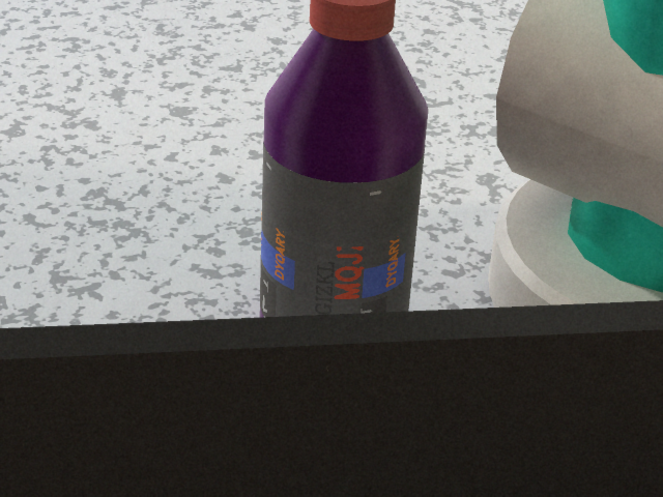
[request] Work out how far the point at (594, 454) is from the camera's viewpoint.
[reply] The camera is separated from the point at (594, 454) by 304mm.
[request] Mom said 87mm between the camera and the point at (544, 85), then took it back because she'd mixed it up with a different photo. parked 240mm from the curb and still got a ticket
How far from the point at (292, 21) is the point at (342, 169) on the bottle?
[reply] The vector from the point at (342, 169) on the bottle to the point at (292, 21) has a length of 347mm.
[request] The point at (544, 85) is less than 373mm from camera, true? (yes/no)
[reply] No
